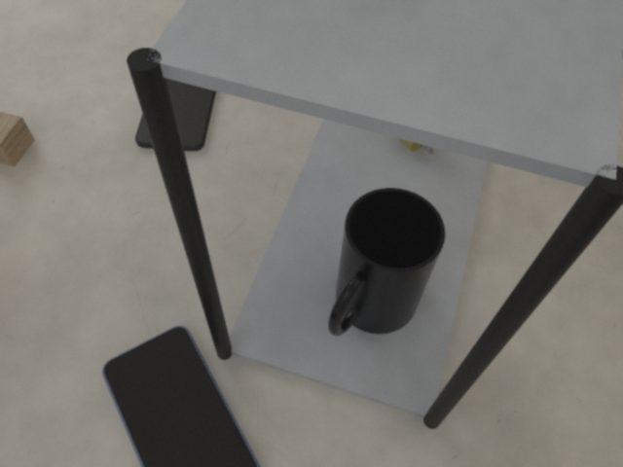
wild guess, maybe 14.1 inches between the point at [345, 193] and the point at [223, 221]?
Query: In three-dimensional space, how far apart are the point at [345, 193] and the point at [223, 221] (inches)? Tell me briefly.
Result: Just about 4.9 inches.
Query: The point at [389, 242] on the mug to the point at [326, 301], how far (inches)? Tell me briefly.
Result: Close to 3 inches.
